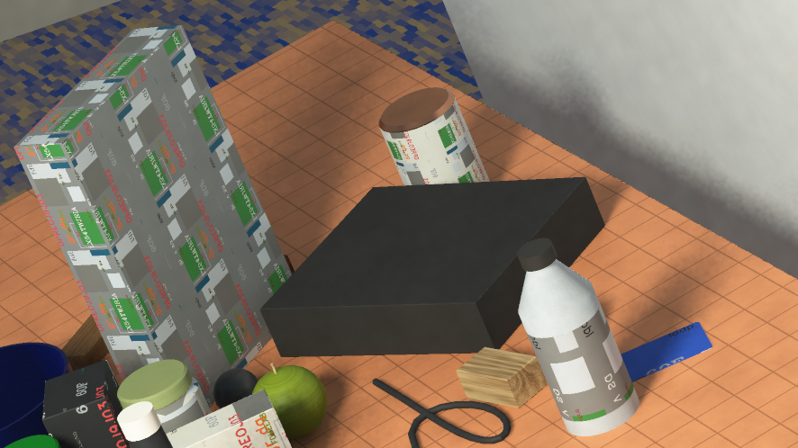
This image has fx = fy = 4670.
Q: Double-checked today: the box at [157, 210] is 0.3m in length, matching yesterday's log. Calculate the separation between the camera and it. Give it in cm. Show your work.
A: True size ≈ 30.0 cm (your figure)
Edges: (90, 71), (229, 369)
Apparent size = √((229 − 90)² + (369 − 71)²) = 329 px
Depth = focal length × true size / apparent size = 4670 × 30.0 / 329 = 425.8 cm
